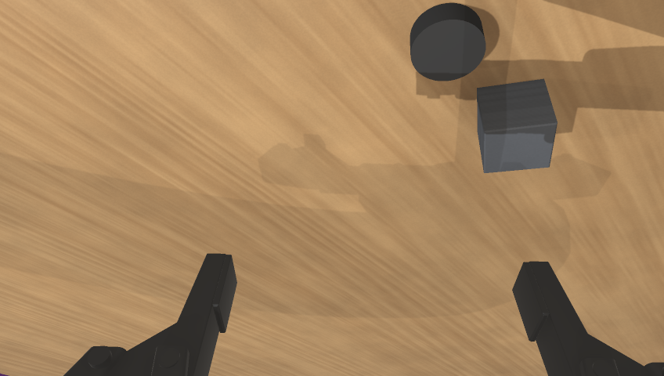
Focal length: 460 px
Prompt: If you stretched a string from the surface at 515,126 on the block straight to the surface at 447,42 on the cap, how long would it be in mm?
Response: about 43 mm

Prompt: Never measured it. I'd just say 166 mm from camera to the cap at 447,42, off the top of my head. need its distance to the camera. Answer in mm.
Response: about 171 mm

